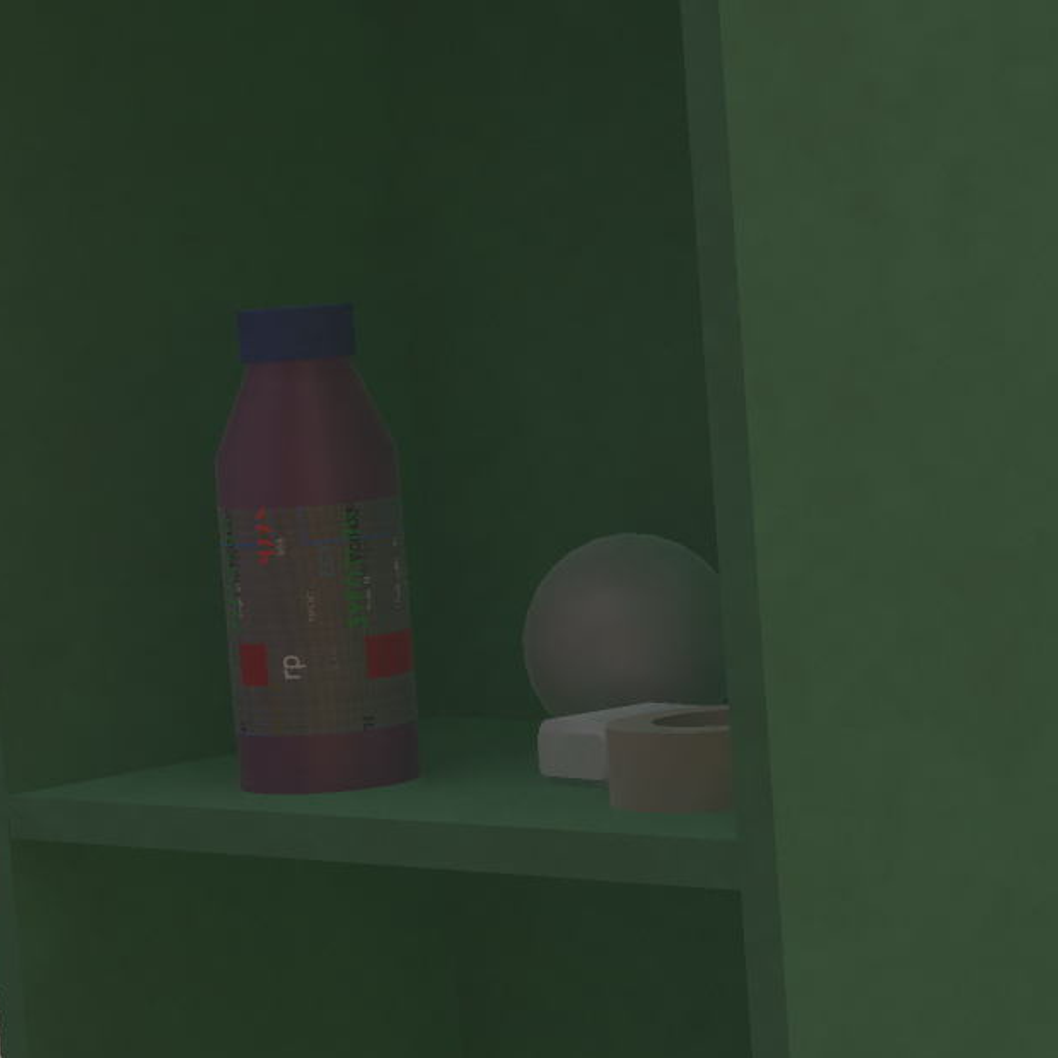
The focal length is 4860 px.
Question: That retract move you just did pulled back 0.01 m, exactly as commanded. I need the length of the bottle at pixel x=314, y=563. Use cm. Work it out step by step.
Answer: Distance ~ 123.2 cm
Edge pixels: (294, 306), (331, 790)
Size in pixels = sqrt((331 - 294)**2 + (790 - 306)**2) = 485 px
Real size = distance * size in pixels / focal length = 123.2 * 485 / 4860 = 12.3 cm
